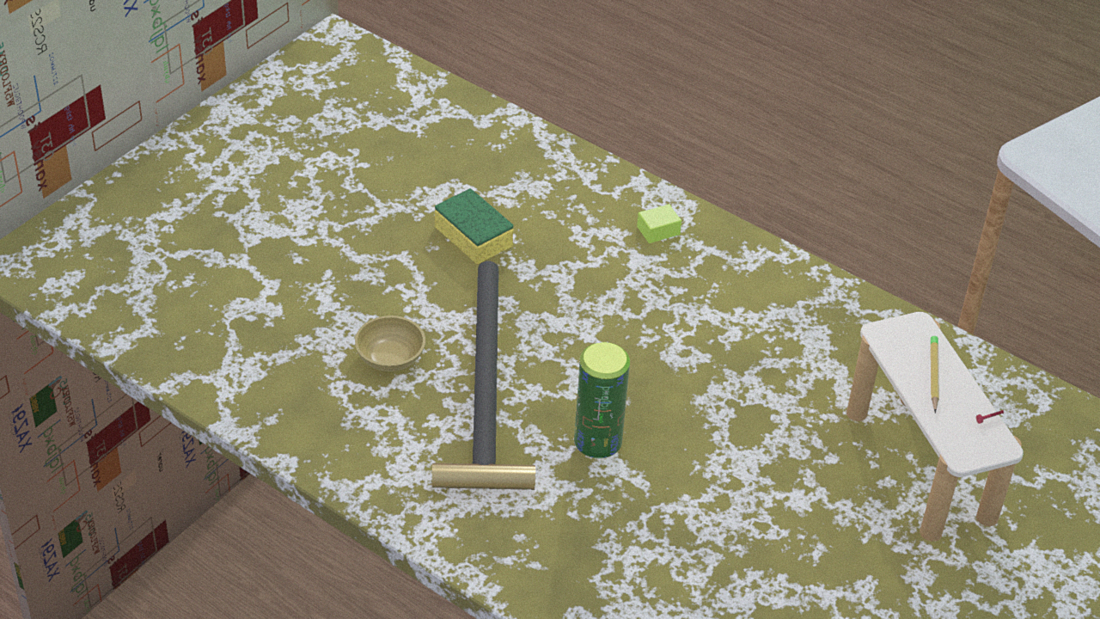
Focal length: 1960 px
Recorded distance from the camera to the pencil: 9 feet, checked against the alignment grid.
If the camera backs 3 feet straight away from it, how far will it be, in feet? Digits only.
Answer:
12
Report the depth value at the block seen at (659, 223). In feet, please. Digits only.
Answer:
10
